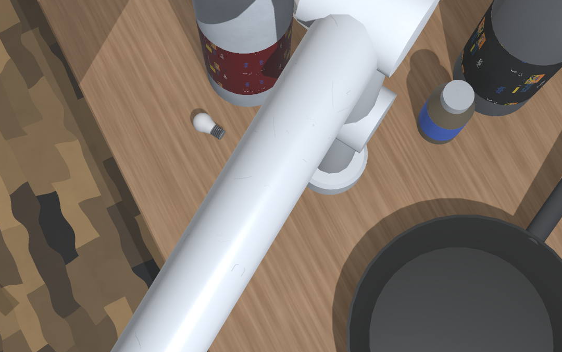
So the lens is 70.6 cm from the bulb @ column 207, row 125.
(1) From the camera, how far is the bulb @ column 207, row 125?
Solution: The depth is 70.6 cm.
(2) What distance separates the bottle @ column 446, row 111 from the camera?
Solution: The camera is 65.7 cm from the bottle @ column 446, row 111.
